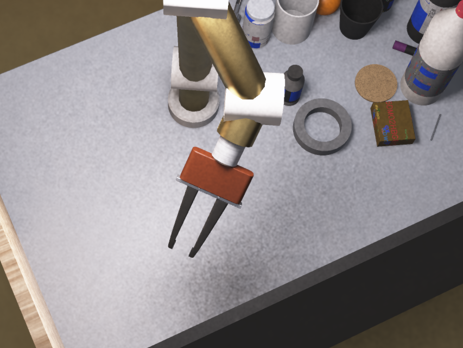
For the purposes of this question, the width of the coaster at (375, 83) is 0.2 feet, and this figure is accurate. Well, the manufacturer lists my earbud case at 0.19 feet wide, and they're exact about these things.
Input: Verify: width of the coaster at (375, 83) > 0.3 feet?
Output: No.
